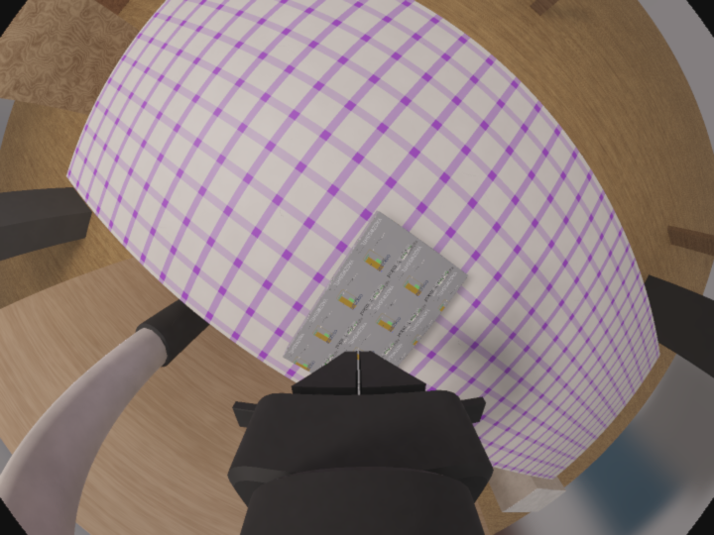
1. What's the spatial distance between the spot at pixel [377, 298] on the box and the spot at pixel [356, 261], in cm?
5.5 cm
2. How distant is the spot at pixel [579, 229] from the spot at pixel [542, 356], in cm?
24.6 cm
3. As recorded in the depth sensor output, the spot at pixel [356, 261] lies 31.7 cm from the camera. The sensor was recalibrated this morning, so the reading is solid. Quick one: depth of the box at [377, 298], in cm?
32.9 cm
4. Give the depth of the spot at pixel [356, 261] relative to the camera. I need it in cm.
31.7 cm
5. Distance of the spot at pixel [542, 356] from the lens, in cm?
39.9 cm
